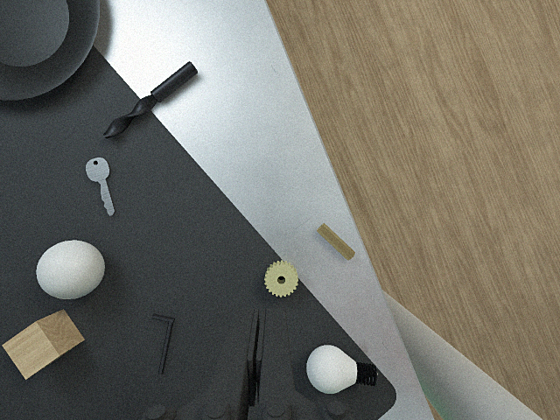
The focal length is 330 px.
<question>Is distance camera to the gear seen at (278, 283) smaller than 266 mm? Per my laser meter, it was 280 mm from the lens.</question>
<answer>Nope</answer>
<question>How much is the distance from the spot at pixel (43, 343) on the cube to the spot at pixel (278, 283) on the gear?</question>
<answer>About 193 mm</answer>
